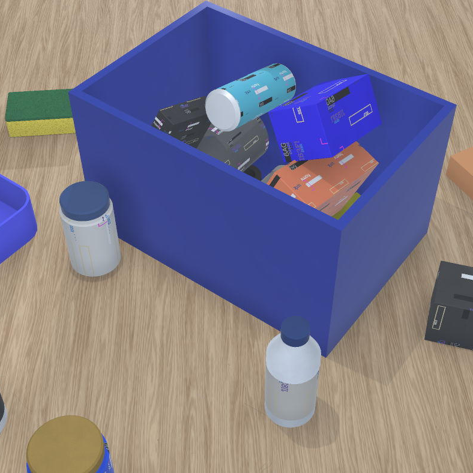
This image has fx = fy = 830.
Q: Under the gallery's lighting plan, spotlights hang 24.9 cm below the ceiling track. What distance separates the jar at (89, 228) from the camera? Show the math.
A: Actual size ≈ 6.2 cm
Opposite edges: (64, 232), (115, 224)
Size in the image = √((115 - 64)² + (232 - 224)²) = 52 px
Distance from the camera = focal length × actual size / size in the image = 830 × 6.2 / 52 = 99.0 cm
